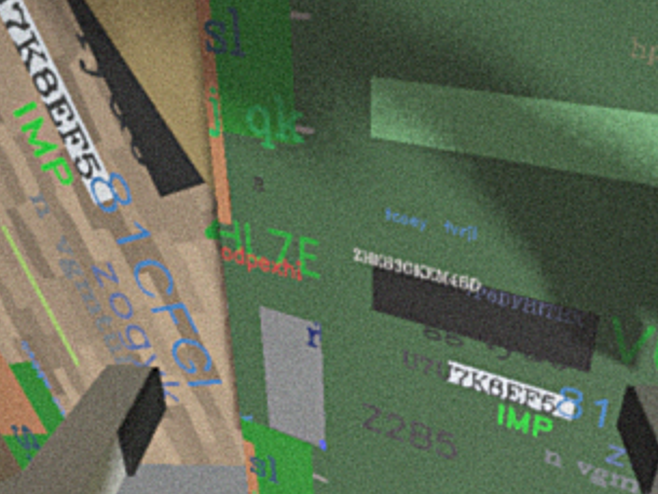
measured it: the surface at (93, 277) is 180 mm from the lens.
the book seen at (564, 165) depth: 84 mm.
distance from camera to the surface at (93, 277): 180 mm.
